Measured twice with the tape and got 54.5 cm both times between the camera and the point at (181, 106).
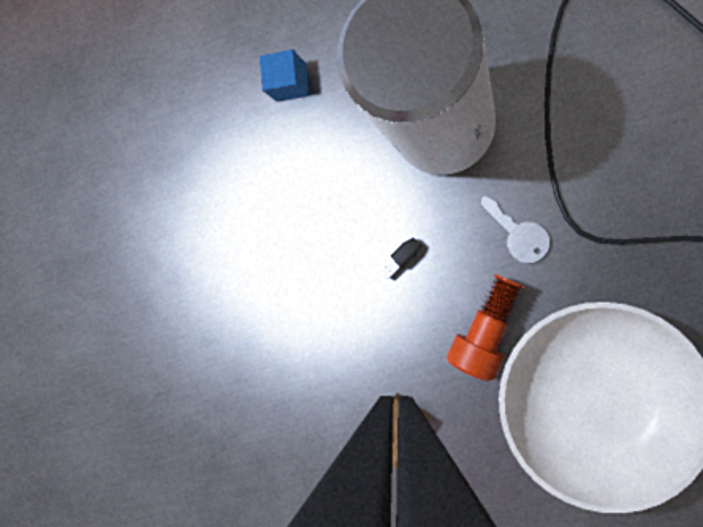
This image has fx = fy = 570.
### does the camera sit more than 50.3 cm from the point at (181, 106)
yes

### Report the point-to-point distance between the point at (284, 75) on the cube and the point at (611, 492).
approx. 41 cm

